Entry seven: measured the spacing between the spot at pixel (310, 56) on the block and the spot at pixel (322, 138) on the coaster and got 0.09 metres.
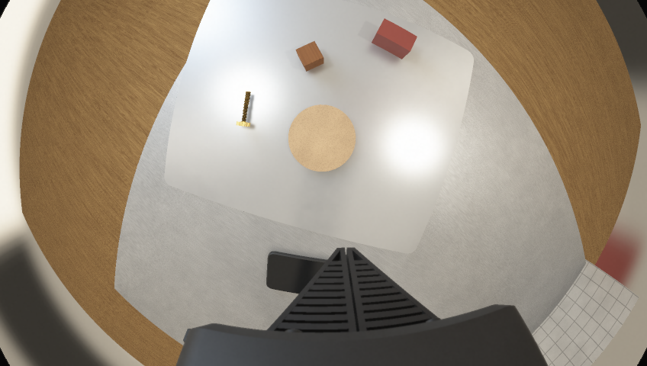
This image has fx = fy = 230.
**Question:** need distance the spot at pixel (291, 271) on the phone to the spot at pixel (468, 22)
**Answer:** I get 1.435 metres.

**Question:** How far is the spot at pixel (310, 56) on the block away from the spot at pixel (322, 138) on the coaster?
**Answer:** It's 0.09 metres, as stated.

